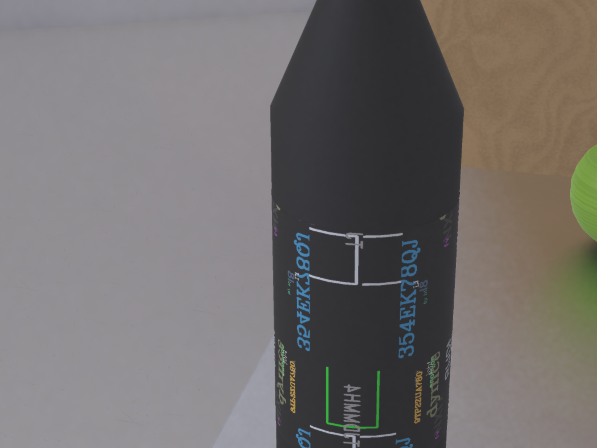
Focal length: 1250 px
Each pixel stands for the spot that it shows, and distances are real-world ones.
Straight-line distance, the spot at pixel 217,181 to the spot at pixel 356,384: 97 inches.
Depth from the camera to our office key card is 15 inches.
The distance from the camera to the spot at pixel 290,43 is 153 inches.
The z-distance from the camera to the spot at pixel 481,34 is 44 inches.
